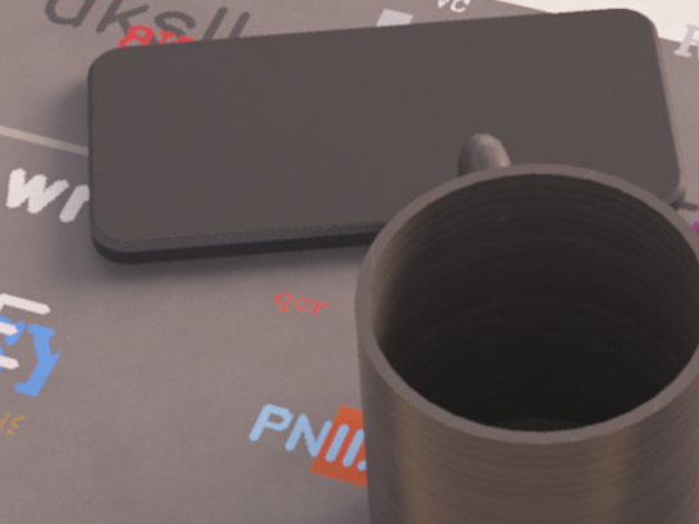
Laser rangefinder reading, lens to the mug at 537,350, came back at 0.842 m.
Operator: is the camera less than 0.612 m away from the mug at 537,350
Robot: no
